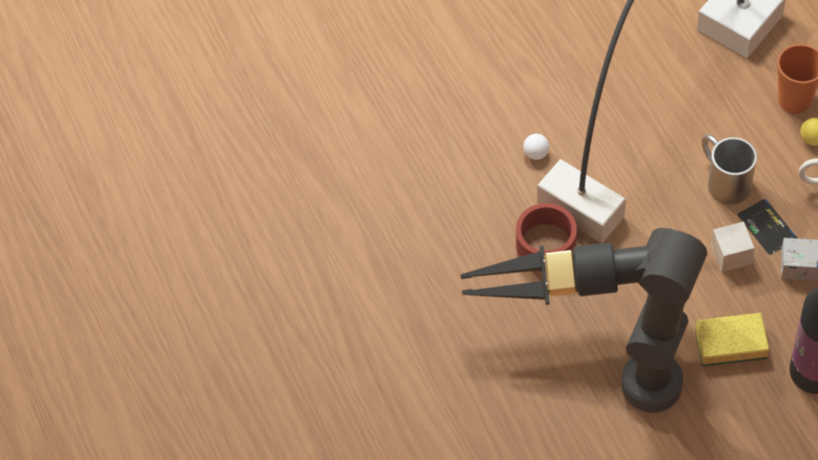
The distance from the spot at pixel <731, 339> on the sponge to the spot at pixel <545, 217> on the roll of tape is 0.3 metres.
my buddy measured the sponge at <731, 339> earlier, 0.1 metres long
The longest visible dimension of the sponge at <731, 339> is 0.1 metres.
